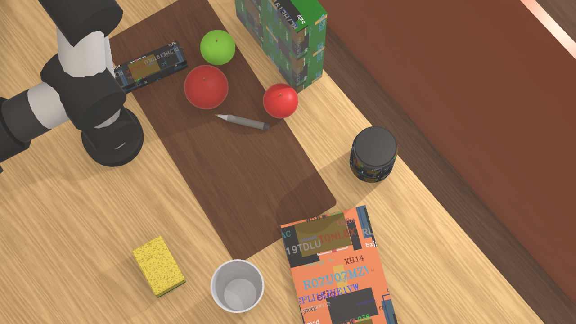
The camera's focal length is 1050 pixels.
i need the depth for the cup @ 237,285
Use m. 1.84 m.
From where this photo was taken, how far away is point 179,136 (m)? 1.91 m.
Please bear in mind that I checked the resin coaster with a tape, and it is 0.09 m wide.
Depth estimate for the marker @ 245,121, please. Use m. 1.9 m.
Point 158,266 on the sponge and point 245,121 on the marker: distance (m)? 0.31 m.
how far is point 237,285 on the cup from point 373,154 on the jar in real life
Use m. 0.33 m.
